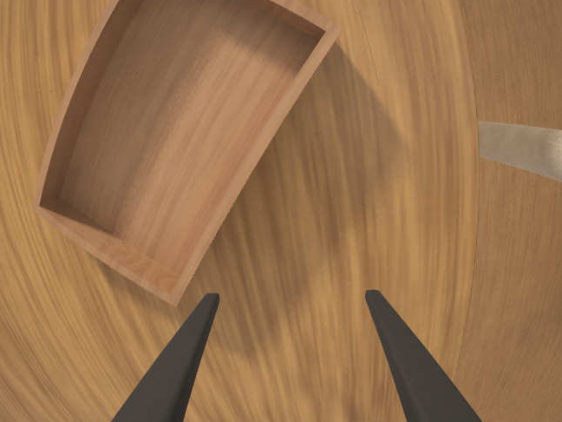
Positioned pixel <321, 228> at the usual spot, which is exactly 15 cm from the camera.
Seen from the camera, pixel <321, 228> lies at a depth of 15 cm.
